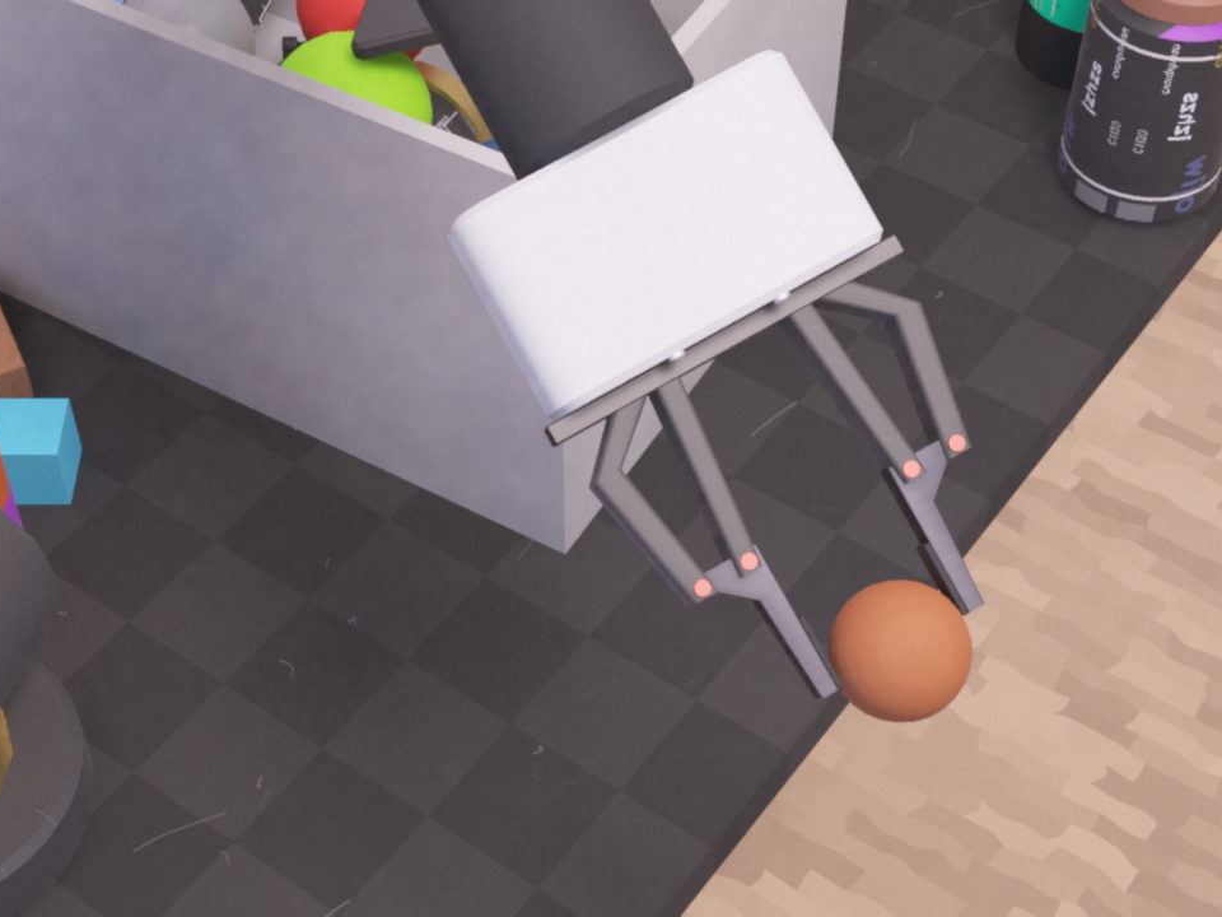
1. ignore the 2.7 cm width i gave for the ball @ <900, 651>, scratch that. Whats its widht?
approximately 3.9 cm
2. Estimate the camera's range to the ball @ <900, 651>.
approximately 60.4 cm
